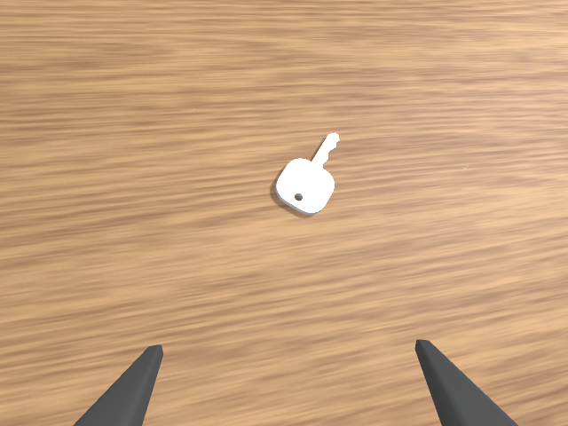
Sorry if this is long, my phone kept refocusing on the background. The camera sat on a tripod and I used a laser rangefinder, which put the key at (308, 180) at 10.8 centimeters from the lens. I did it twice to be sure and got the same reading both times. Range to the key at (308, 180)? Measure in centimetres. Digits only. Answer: 10.8
